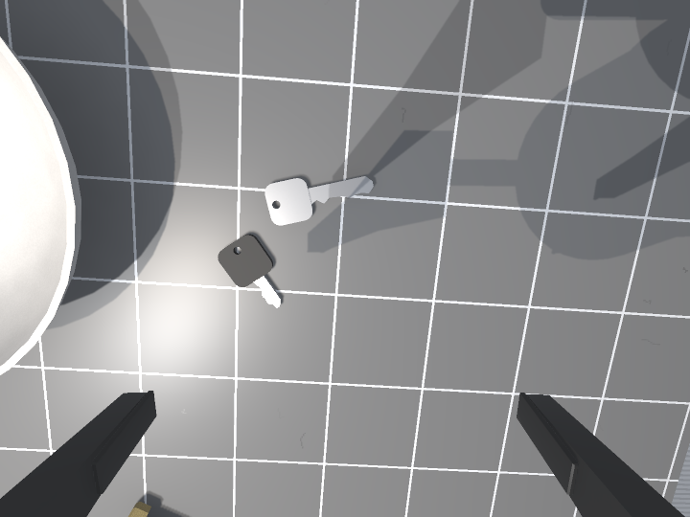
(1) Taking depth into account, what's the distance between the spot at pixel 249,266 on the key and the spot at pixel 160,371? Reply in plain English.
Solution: Close to 3.1 inches.
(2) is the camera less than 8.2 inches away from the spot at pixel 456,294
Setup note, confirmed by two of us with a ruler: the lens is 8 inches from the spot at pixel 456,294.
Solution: Yes
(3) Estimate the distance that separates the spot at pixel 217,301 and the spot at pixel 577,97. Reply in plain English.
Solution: Straight line: 7.6 inches.
